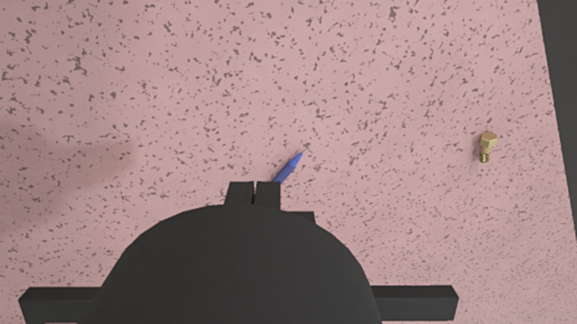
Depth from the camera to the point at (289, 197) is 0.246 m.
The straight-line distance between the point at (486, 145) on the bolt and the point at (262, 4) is 0.171 m.
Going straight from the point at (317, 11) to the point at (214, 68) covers 0.056 m.
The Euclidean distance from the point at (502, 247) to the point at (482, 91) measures 0.19 m.
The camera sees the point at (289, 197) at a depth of 0.246 m.
